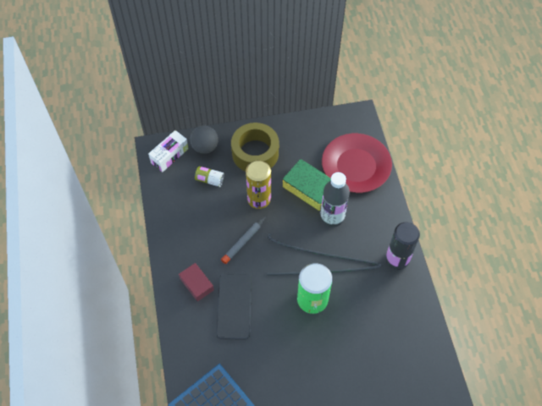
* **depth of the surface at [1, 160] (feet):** 9.3
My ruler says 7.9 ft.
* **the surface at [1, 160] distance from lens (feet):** 7.9
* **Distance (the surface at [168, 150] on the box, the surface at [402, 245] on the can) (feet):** 1.6
